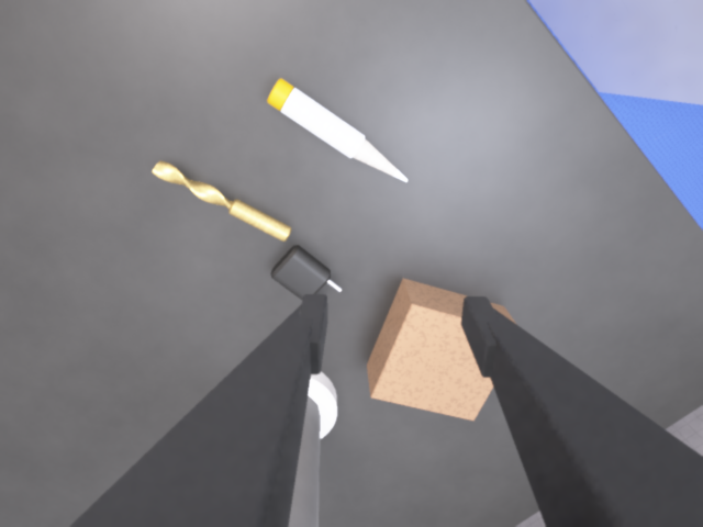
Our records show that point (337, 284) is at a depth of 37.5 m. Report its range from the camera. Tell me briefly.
About 37.5 centimetres, going by the photo. Is 37.5 m a typo?
